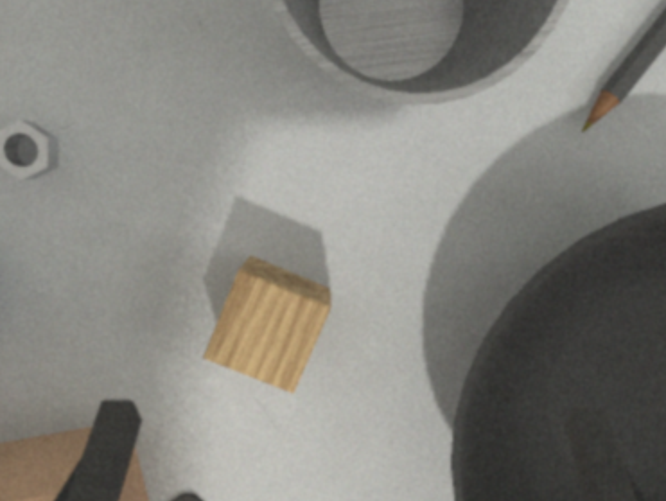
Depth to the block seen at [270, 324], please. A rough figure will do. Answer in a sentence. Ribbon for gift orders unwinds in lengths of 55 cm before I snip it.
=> The depth is 22 cm.
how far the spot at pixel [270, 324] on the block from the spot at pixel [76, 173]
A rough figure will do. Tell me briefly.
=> Close to 10 cm.
